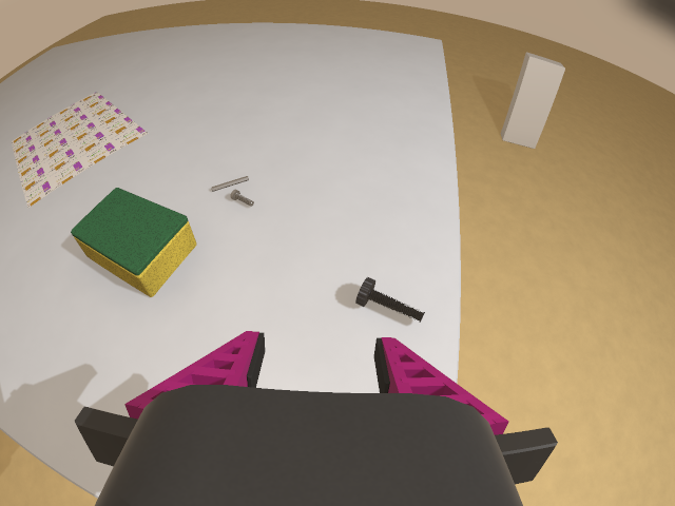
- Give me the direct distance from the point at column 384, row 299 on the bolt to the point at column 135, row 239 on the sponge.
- It's about 22.1 centimeters.
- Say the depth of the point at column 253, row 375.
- Roughly 9.1 centimeters from the viewpoint.
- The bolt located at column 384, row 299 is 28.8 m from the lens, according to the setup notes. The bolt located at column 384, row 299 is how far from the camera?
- About 28.8 centimeters, going by the photo. Is 28.8 m a typo?
